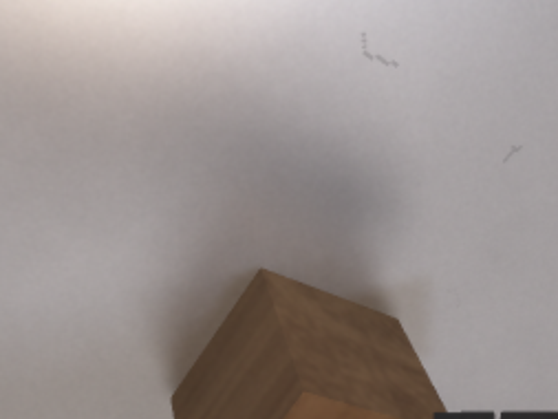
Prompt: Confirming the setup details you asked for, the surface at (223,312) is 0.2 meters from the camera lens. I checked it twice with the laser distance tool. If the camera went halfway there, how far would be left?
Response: 0.1 meters

